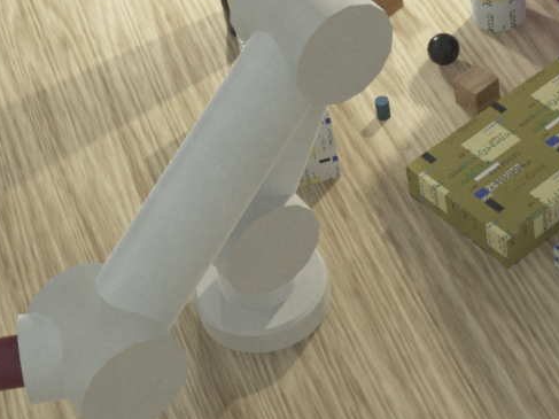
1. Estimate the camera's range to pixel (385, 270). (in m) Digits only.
1.67
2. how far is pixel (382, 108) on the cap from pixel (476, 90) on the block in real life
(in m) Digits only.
0.11
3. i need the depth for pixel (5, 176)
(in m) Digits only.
1.86
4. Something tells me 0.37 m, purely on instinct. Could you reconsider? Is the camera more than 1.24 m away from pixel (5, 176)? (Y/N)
Y
